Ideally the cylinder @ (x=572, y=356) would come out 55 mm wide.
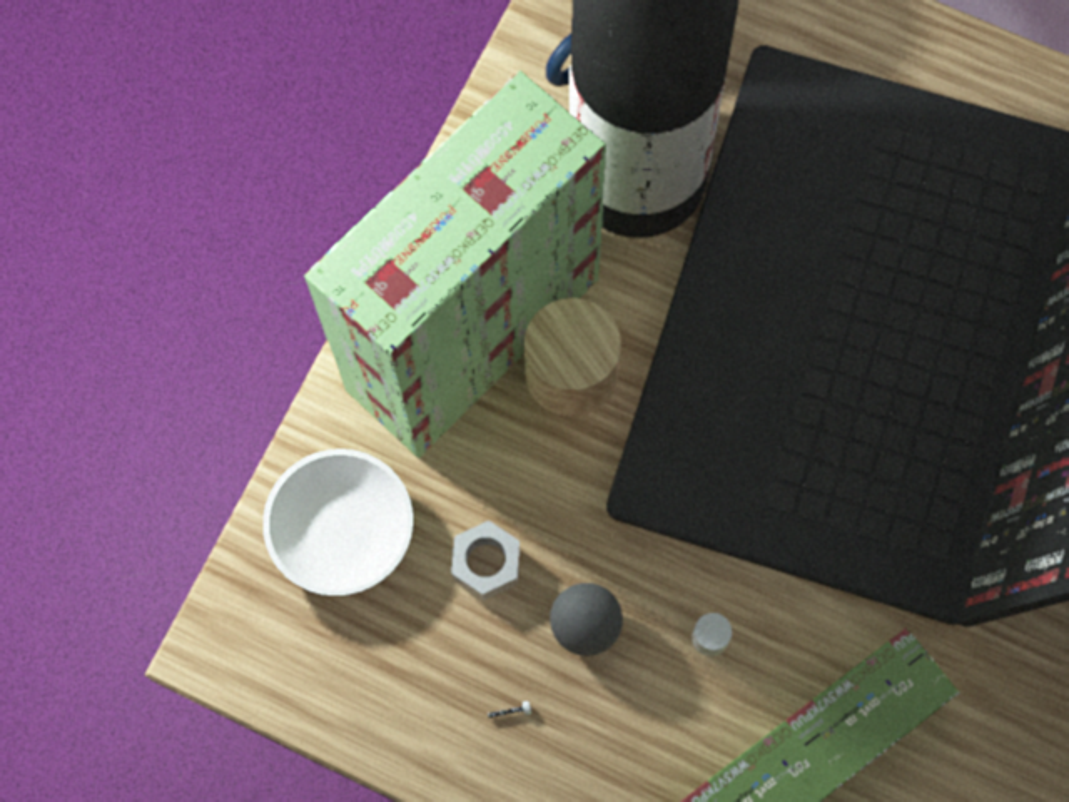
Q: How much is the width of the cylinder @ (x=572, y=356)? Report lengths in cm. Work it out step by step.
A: Distance from the camera ≈ 113.8 cm
Edge pixels: (525, 357), (618, 357)
Span in the image = 618 - 525 = 93 px
Focal length ≈ 1920 px
Actual span = distance from the camera · span in the image / focal length = 113.8 · 93 / 1920 = 5.5 cm
